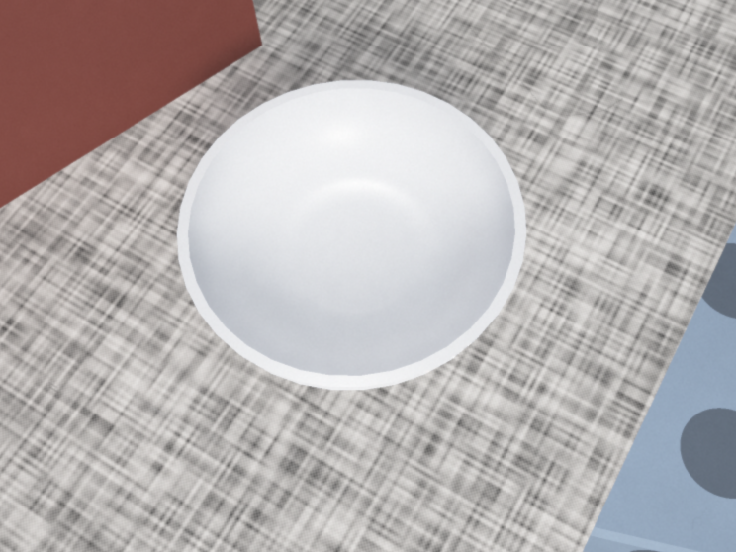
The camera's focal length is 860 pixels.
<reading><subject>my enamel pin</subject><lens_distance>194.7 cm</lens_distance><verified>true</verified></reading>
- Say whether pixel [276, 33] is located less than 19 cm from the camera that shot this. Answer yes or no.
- no
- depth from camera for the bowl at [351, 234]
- 26.3 cm
